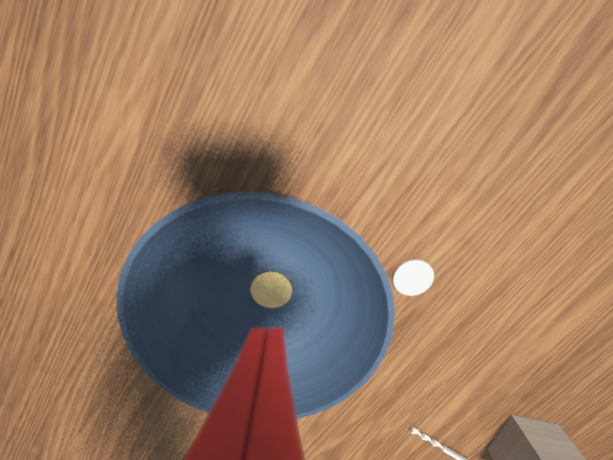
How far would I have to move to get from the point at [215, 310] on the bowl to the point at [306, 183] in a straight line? Around 3.5 inches.
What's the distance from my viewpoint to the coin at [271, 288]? Around 6.9 inches.
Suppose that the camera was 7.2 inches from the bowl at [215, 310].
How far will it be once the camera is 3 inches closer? 4.2 inches.
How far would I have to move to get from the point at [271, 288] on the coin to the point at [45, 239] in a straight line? Around 4.9 inches.
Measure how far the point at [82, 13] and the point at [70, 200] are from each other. Around 3.4 inches.
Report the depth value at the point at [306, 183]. Around 6.3 inches.
